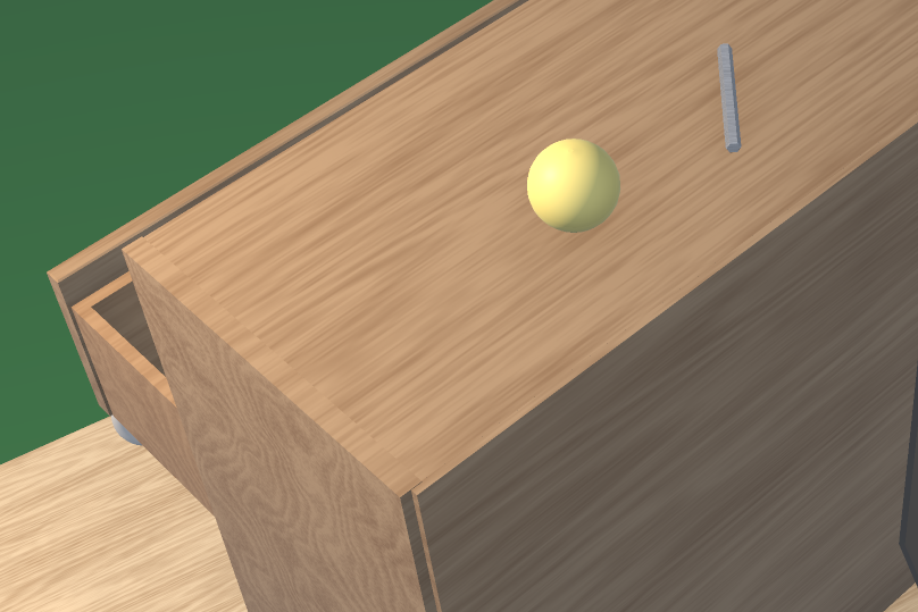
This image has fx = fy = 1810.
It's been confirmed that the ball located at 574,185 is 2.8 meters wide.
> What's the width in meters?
2.8 meters can't be right. It looks like about 0.04 meters.
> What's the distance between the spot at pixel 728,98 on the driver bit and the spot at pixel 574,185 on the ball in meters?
Roughly 0.11 meters.
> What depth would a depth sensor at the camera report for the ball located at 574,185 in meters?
The camera is 0.75 meters from the ball located at 574,185.
